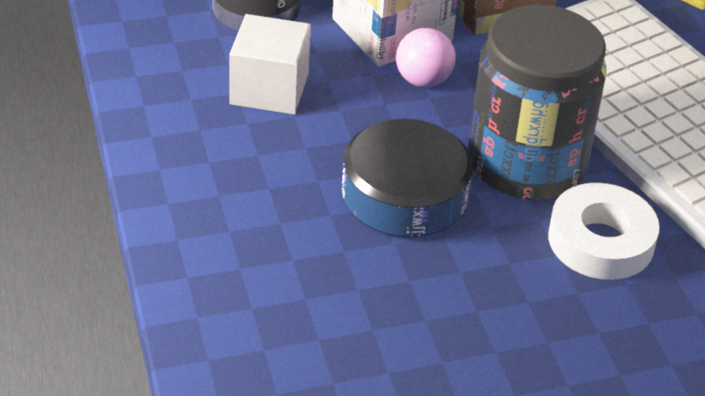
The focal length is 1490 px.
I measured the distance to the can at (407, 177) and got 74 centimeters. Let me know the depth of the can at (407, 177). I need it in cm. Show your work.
Depth = 74.0 cm (given)
Answer: 74.0 cm
